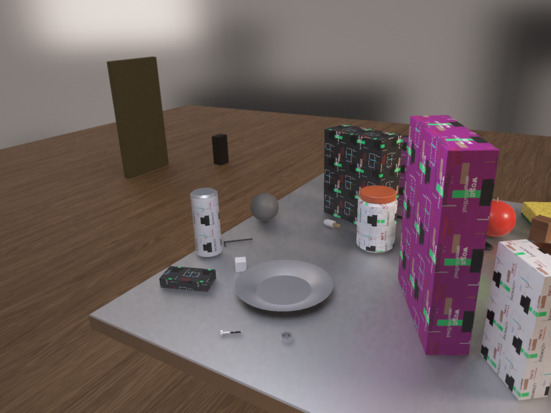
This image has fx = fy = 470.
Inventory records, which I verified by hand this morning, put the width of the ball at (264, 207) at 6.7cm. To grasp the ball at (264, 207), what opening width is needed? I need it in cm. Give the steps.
Actual size ~ 6.7 cm (as stated)
There's nothing to calculate: the width is 6.7 cm.
